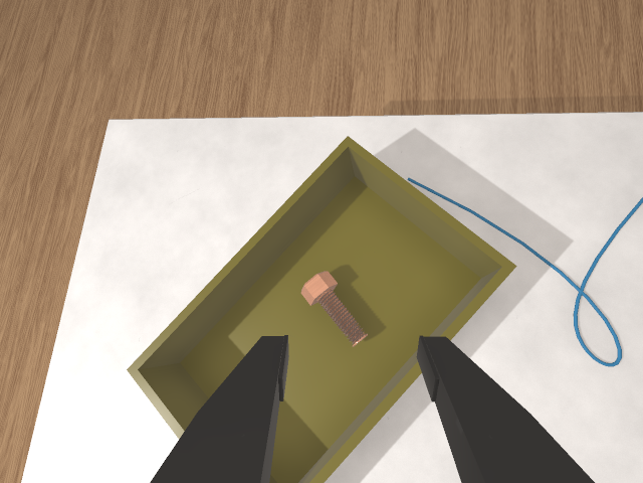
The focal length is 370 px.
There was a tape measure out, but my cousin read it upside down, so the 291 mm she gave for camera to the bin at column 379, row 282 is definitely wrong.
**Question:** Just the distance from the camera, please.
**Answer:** 385 mm

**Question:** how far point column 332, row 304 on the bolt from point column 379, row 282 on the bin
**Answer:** 57 mm

